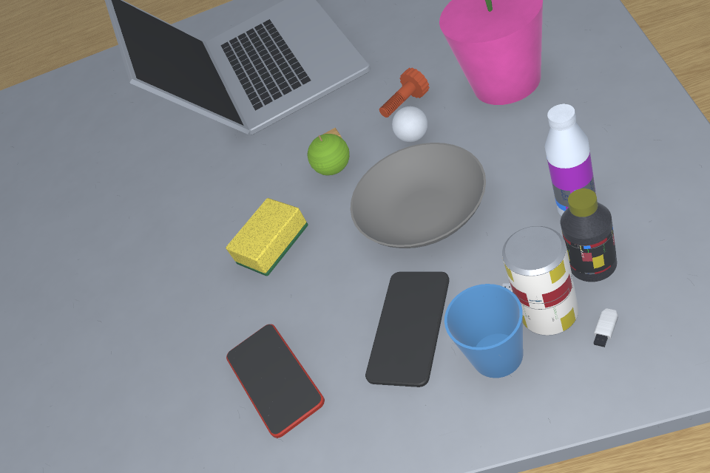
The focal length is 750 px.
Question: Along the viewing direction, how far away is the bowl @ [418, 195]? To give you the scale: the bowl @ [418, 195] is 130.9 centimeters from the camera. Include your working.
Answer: Distance = 130.9 cm (your figure)
There's nothing to calculate: the depth is 130.9 cm.
